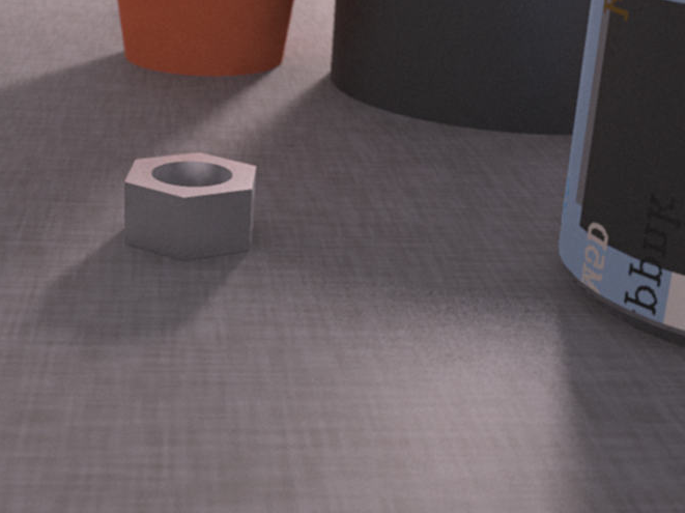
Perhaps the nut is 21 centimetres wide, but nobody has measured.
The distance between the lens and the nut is 23 centimetres.
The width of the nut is 2.6 centimetres.
